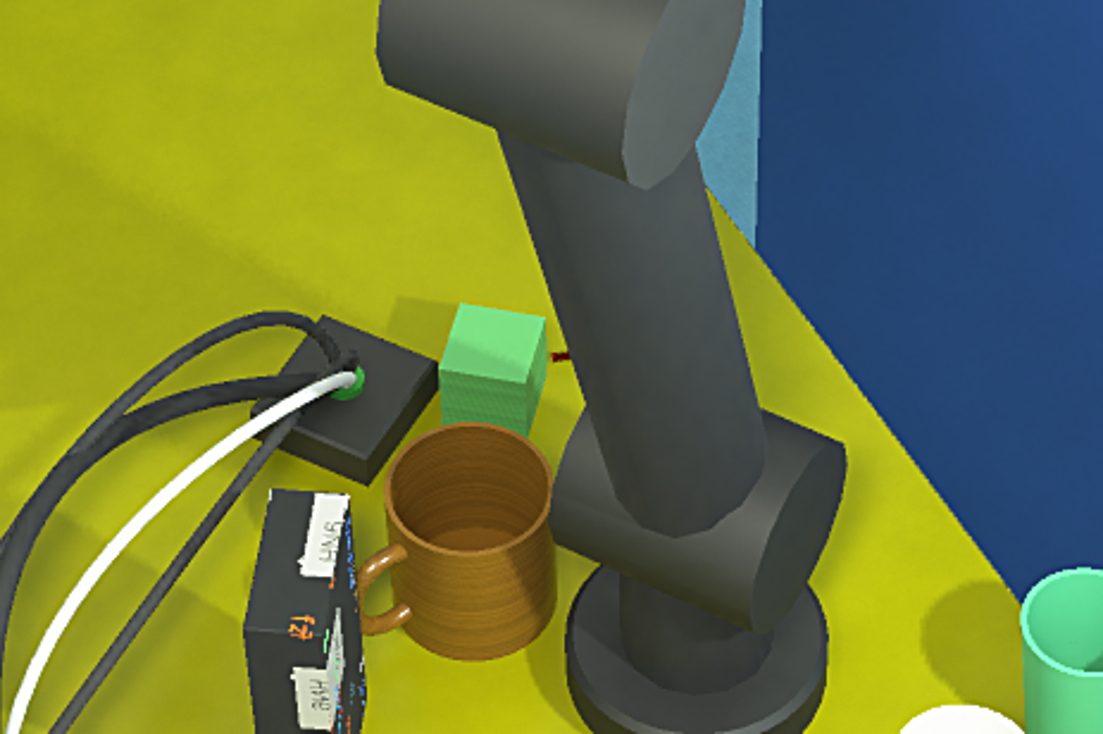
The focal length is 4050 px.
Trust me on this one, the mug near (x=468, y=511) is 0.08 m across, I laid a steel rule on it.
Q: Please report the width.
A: 0.08 m
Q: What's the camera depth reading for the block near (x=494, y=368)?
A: 2.12 m
